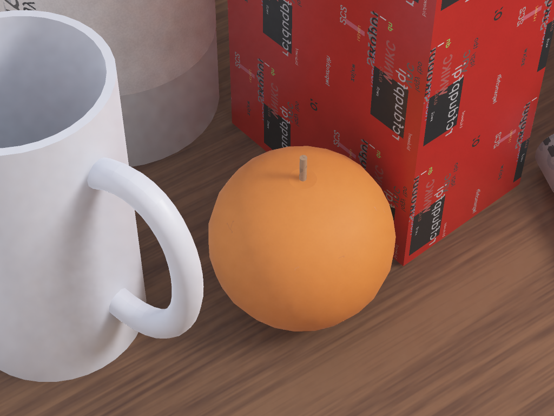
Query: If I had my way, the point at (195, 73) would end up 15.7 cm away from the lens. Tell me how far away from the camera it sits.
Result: 47.6 cm
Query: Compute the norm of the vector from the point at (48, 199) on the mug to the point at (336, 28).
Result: 12.1 cm
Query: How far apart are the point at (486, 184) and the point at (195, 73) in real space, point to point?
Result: 12.4 cm
